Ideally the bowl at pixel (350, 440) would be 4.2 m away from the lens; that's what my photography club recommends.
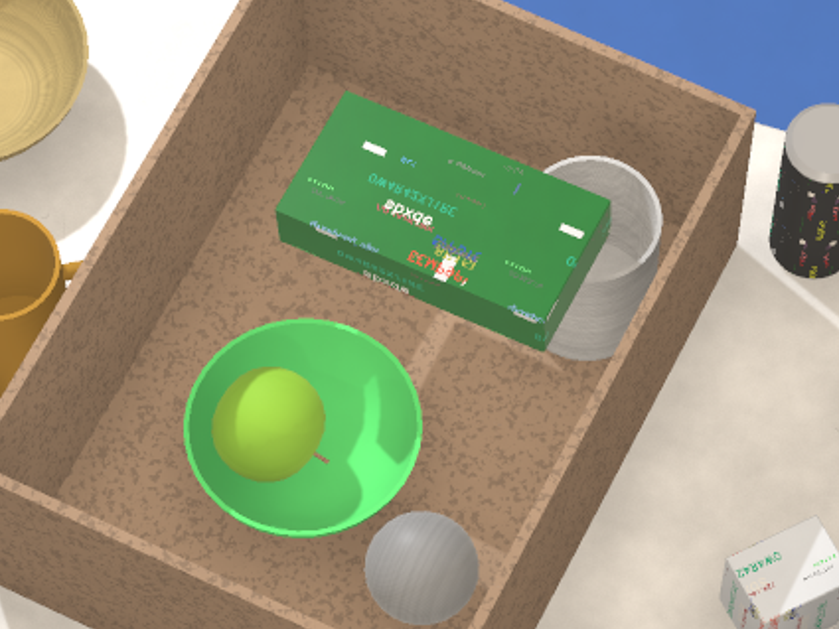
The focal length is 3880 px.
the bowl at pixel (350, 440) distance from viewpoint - 2.33 m
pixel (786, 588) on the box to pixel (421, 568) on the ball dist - 0.21 m
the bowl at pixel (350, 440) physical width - 0.14 m
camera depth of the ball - 2.23 m
